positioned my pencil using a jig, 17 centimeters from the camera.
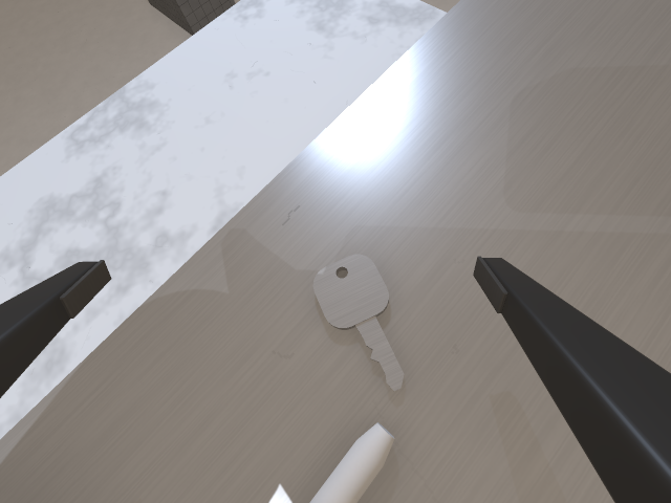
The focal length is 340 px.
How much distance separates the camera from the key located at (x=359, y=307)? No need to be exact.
11 centimeters
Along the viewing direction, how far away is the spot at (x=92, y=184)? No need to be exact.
15 centimeters
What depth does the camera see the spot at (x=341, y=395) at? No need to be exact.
10 centimeters
